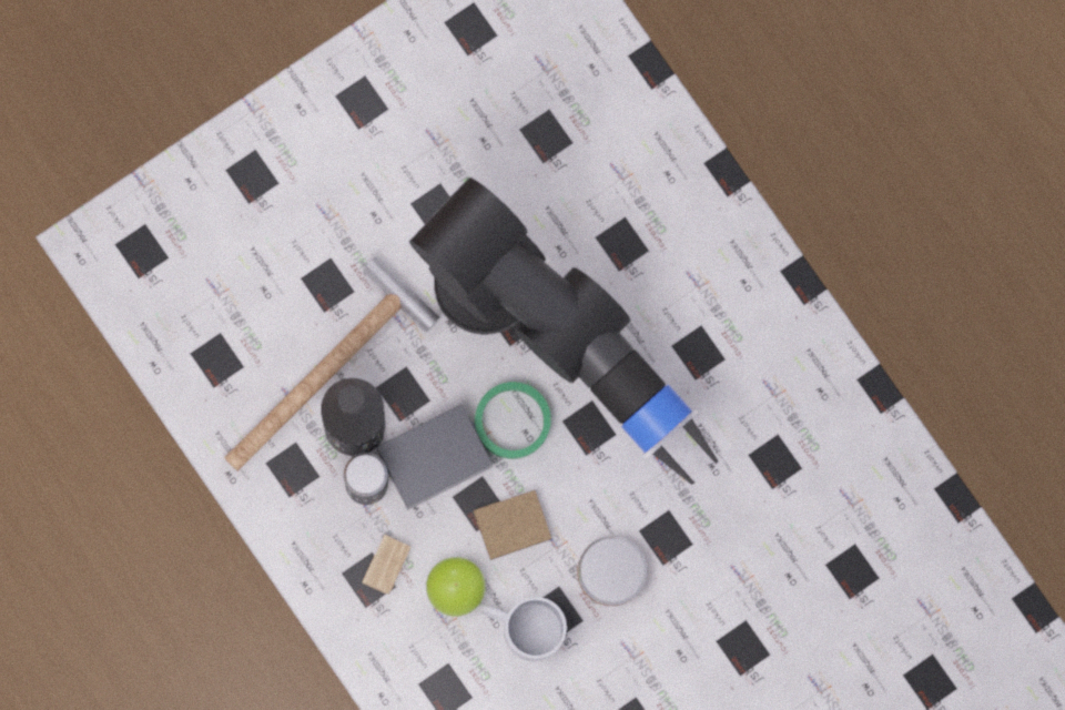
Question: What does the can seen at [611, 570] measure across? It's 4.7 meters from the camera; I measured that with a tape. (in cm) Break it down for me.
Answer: Distance from the camera = 470.0 cm (from the question)
Edges: (577, 571), (646, 571)
Apparent span = 646 - 577 = 69 px
Focal length: about 3860 px
True span = distance from the camera * apparent span / focal length = 470.0 * 69 / 3860 = 8.4 cm
